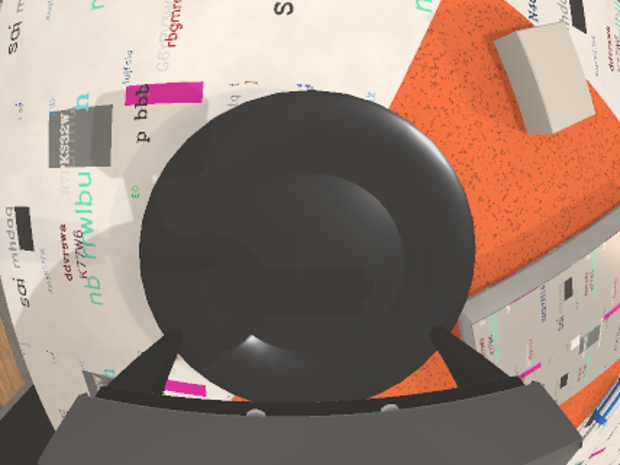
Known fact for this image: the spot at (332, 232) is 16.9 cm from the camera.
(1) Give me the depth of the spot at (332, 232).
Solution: Using the given value, 16.9 cm.
